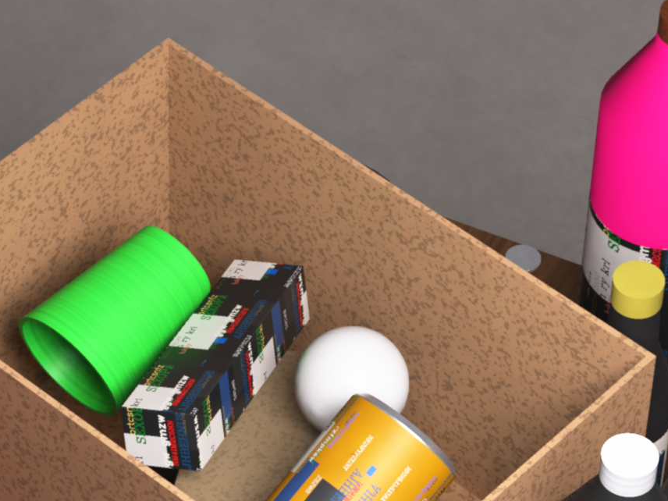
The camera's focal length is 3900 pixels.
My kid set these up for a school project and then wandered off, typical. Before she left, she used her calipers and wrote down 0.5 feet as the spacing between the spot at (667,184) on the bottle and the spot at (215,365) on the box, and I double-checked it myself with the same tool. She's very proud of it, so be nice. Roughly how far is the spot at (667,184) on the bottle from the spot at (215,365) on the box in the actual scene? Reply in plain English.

0.5 feet

